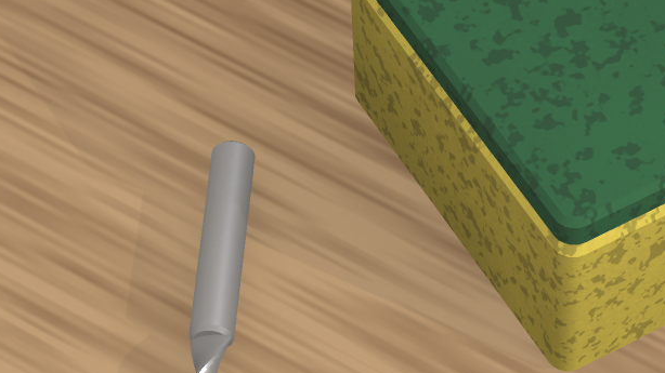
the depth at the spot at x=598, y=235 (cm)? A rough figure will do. 45 centimetres.
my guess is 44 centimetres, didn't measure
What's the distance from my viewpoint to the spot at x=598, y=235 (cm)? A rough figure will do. Close to 45 centimetres.
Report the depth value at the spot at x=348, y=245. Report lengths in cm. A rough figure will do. Around 49 centimetres.
